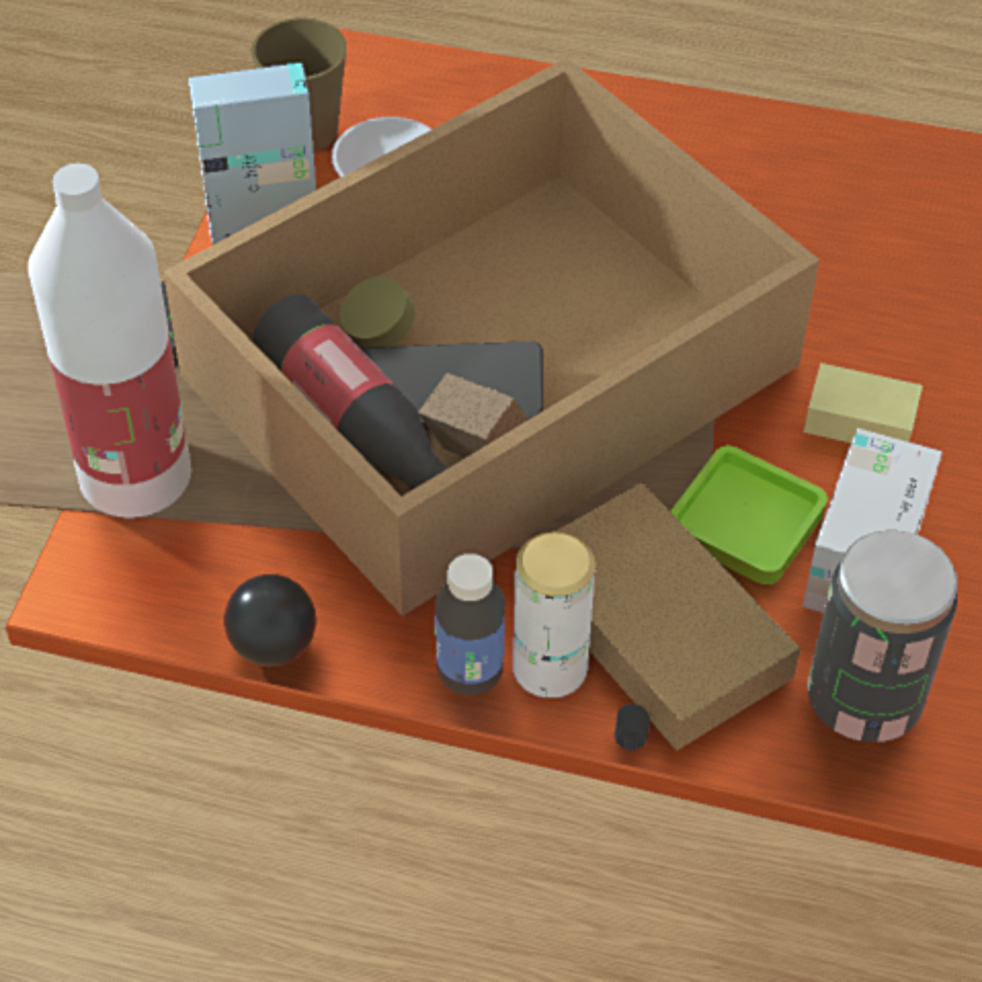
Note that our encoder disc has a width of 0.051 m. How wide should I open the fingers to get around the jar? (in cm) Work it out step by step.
Distance from the camera ~ 136.8 cm
Edges: (822, 617), (942, 653)
Span in the image = sqrt((942 - 822)**2 + (653 - 617)**2) = 125 px
Focal length ~ 2060 px
Real span = distance from the camera * span in the image / focal length = 136.8 * 125 / 2060 = 8.3 cm
